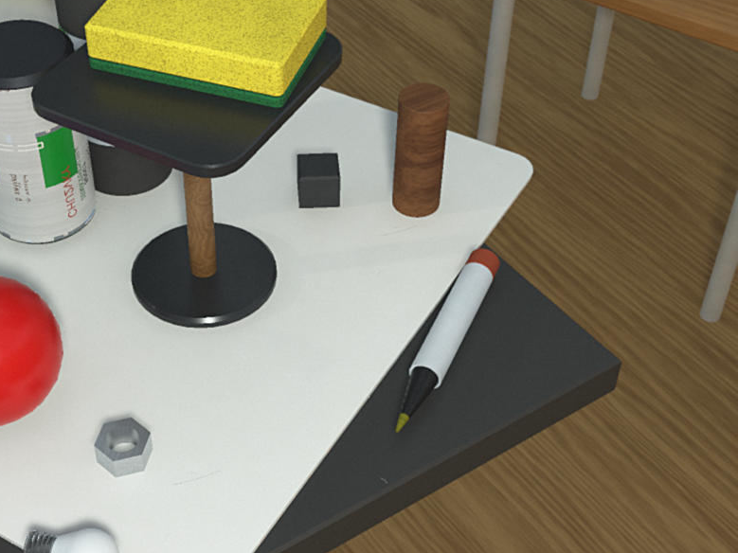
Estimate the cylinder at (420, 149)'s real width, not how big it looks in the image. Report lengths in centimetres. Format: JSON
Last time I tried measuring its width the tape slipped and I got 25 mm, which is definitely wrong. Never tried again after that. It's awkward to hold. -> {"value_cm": 2.9}
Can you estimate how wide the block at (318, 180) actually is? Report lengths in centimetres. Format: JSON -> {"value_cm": 2.6}
